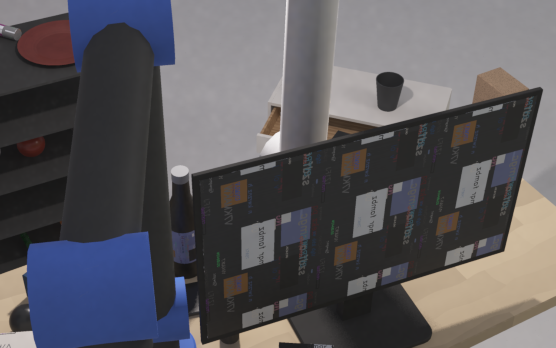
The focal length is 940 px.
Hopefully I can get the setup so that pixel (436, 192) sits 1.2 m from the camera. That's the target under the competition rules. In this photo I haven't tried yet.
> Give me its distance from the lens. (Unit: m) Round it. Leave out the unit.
1.5
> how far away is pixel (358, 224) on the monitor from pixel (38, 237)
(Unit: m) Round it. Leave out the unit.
1.7
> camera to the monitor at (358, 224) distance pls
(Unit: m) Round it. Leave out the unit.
1.5
